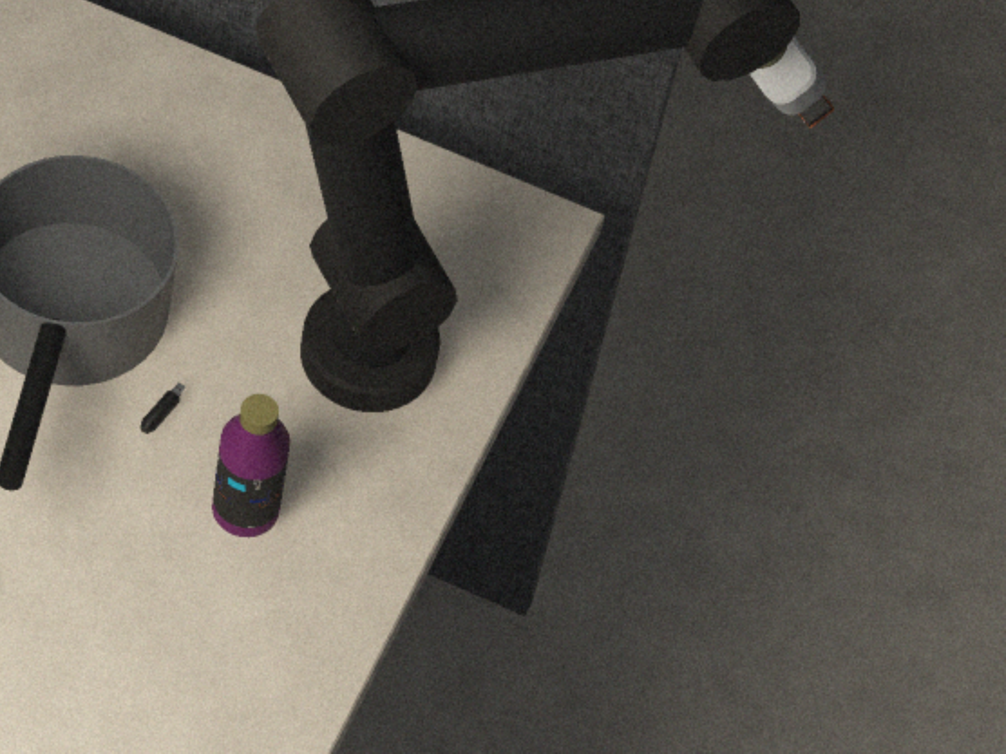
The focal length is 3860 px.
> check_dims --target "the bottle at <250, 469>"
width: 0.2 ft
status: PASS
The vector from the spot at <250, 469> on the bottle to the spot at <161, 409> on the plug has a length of 0.6 ft.
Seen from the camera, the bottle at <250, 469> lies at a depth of 11.2 ft.
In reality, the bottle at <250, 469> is 0.2 ft wide.
